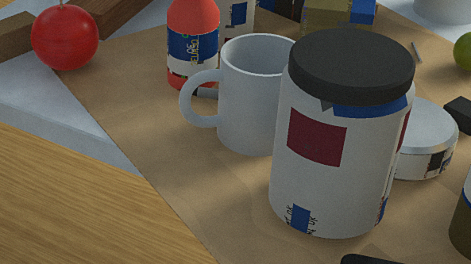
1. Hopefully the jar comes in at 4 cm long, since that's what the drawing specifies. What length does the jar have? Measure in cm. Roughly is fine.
15 cm
